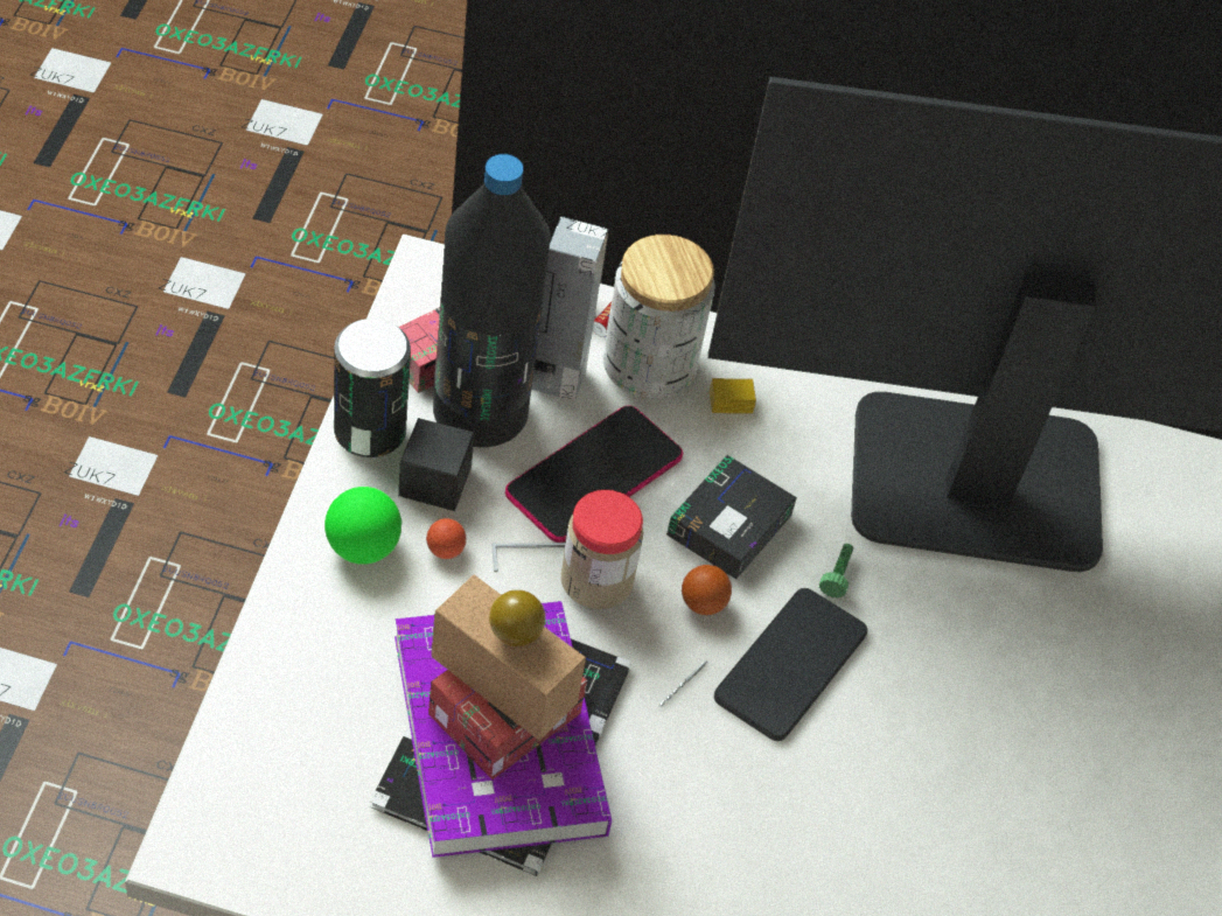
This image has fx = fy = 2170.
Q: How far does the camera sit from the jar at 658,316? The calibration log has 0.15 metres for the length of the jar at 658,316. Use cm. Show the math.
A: Physical span ≈ 15.0 cm (from the question)
Endpoints: (646, 396), (673, 235)
Apparent span = √((673 − 646)² + (396 − 235)²) = 163 px
Distance = focal length × physical span / apparent span = 2170 × 15.0 / 163 = 199.7 cm
